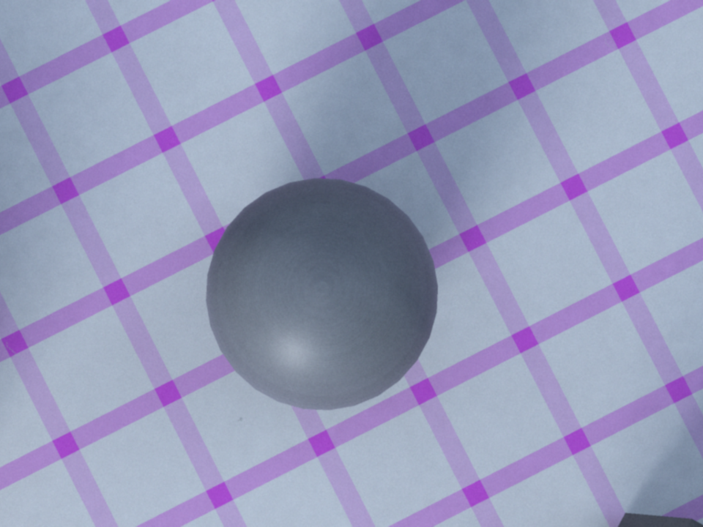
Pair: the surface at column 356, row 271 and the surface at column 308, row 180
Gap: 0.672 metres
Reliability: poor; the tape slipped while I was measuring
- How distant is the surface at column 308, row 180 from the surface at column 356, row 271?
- 0.034 metres
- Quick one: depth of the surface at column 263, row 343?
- 0.753 metres
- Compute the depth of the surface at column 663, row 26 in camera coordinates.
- 0.809 metres
